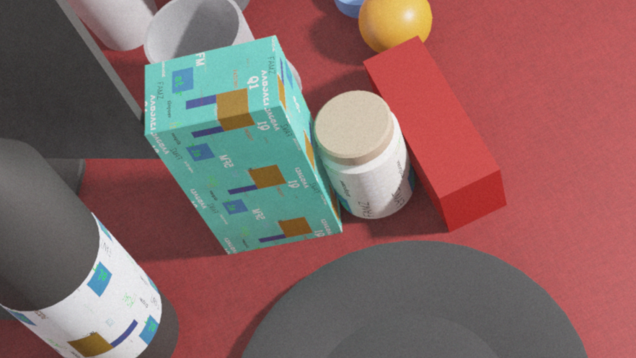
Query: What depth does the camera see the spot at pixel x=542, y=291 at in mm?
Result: About 780 millimeters.
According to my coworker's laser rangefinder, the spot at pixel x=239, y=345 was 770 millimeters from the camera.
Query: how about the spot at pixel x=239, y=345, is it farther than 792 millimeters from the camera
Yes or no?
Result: No.
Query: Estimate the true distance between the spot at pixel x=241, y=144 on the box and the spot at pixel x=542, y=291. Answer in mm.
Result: About 223 millimeters.
